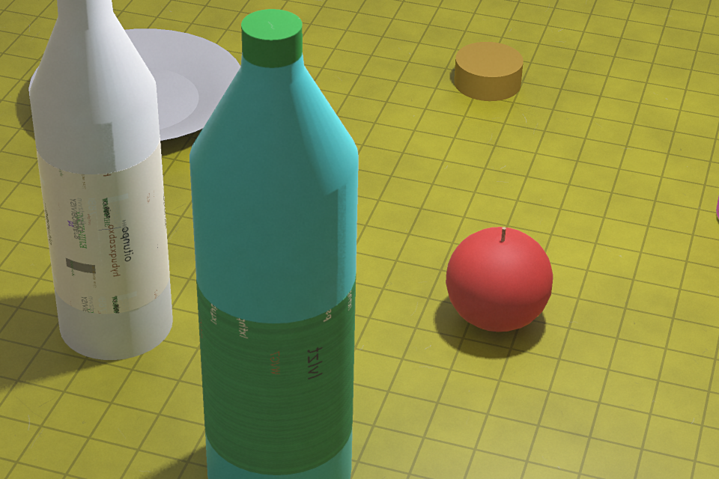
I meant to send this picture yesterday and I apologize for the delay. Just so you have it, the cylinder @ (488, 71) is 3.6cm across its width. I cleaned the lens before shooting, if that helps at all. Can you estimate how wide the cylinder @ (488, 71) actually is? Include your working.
True size = 3.6 cm, as given
So the width is 3.6 cm.
